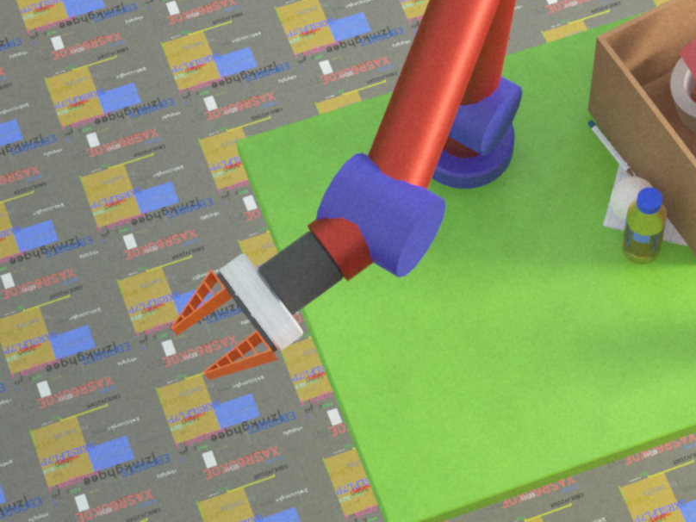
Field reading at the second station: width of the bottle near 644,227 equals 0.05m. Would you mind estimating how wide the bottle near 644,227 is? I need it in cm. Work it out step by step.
Real size = 5.0 cm (your figure)
Answer: 5.0 cm
